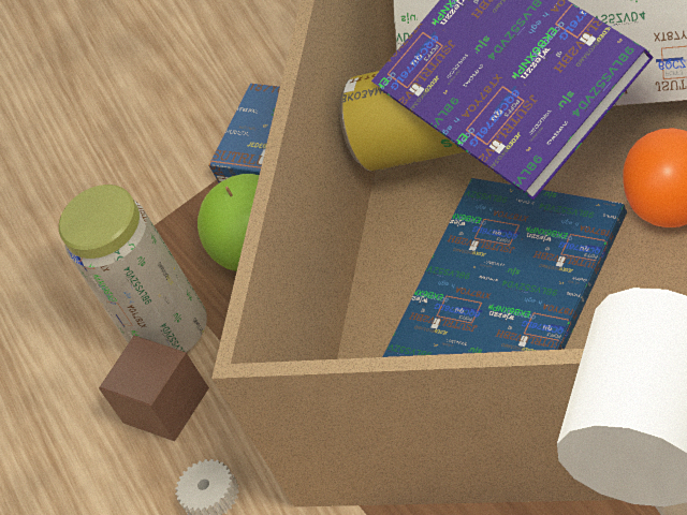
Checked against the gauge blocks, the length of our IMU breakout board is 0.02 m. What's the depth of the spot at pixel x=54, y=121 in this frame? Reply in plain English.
The depth is 2.2 m.
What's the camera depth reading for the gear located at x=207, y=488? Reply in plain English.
The camera is 1.89 m from the gear located at x=207, y=488.
